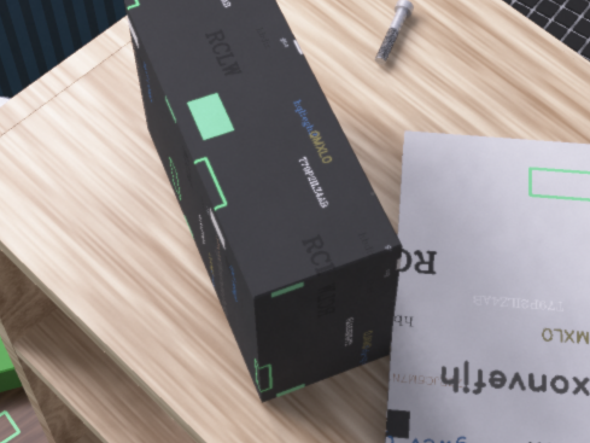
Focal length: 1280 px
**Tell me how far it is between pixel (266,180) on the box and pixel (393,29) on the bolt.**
7.3 inches.

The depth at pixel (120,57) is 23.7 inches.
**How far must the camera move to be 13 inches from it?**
10.7 inches.

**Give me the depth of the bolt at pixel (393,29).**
23.7 inches.

